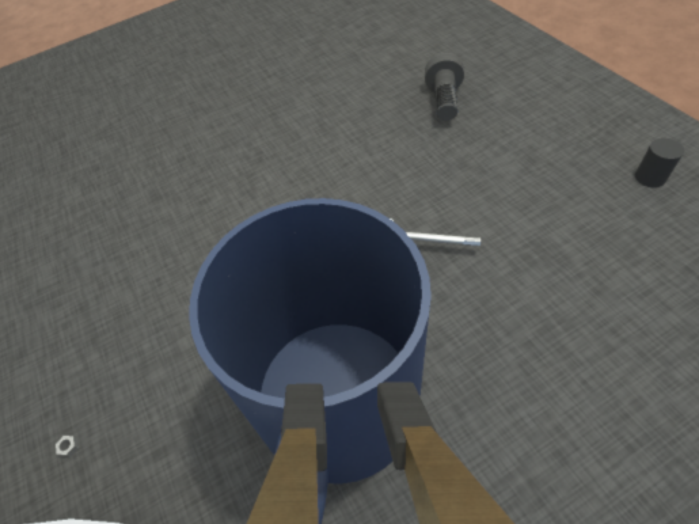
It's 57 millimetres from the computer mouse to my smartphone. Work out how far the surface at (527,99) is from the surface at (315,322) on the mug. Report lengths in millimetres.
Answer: approximately 252 millimetres
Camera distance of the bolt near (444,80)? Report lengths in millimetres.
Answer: approximately 385 millimetres
